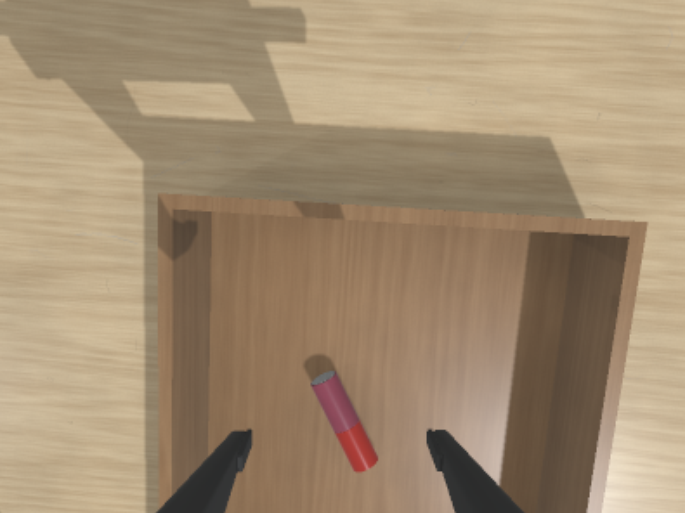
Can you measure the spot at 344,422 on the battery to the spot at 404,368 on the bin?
1.6 inches
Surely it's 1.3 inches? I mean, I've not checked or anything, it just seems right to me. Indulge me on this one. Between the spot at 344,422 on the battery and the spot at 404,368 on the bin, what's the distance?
1.6 inches
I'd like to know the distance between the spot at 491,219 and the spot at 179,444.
6.4 inches
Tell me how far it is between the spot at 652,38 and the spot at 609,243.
4 inches
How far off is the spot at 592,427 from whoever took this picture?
7.8 inches
